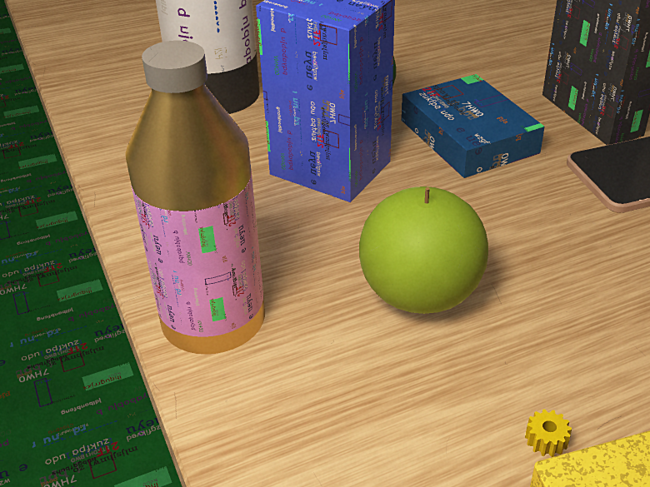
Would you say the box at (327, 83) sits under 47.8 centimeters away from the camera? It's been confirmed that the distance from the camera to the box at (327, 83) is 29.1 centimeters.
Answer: Yes.
